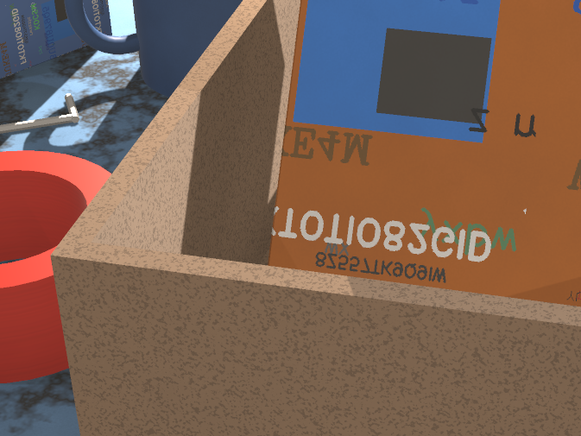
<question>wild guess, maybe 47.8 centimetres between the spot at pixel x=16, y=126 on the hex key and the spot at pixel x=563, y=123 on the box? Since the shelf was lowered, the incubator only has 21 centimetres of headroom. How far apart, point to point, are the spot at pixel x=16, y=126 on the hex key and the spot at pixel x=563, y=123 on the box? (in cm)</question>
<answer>36.3 centimetres</answer>
